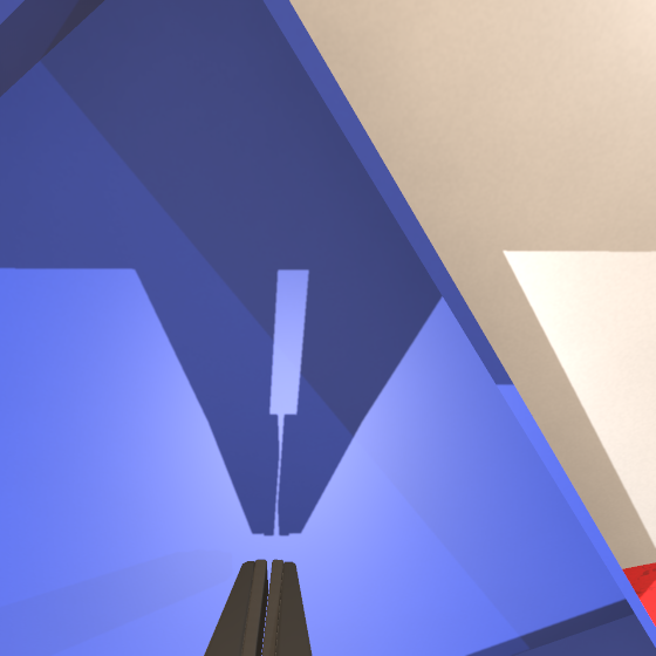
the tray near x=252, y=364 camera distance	9 cm
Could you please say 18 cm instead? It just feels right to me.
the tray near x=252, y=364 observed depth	9 cm
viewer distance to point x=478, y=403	9 cm
